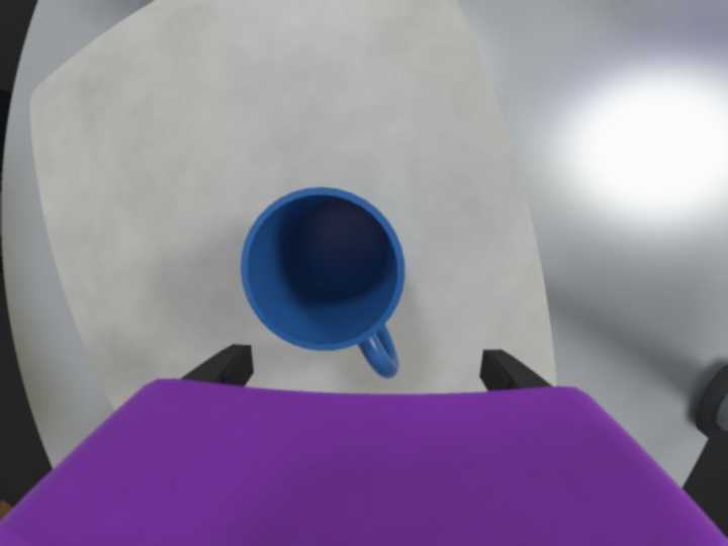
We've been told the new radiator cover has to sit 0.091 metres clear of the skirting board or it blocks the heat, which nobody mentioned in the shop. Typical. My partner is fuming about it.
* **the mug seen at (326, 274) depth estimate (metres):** 0.231
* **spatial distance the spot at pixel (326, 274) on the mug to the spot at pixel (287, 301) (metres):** 0.056
